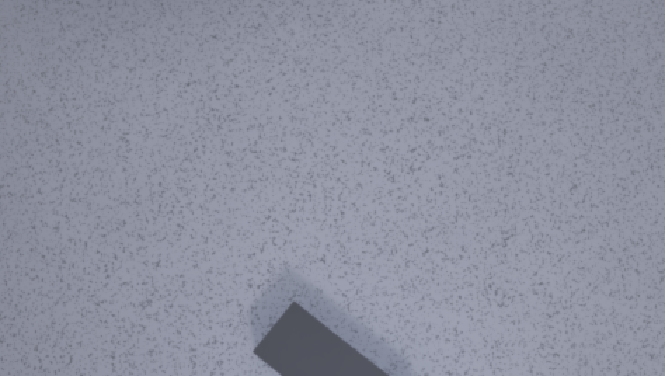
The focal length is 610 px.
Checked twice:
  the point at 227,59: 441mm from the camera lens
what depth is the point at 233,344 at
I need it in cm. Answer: 38 cm.
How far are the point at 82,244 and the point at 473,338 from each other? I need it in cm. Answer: 27.1 cm.
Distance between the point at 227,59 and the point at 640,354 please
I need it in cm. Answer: 36.4 cm.
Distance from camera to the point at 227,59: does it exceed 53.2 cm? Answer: Nope.
